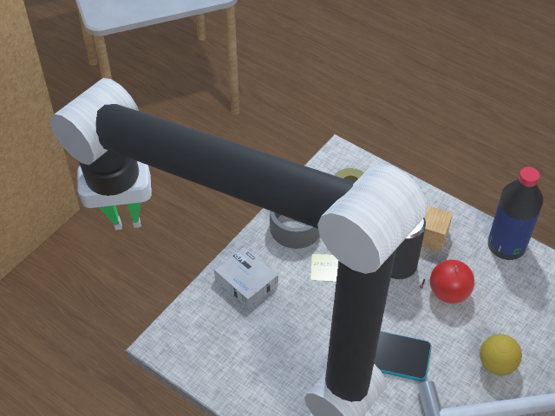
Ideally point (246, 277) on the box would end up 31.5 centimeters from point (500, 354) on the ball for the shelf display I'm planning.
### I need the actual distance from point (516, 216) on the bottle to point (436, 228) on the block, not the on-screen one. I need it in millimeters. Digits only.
136

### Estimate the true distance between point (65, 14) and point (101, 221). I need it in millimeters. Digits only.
963

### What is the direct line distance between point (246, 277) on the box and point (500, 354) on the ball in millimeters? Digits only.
419

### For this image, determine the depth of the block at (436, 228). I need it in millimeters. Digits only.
1531

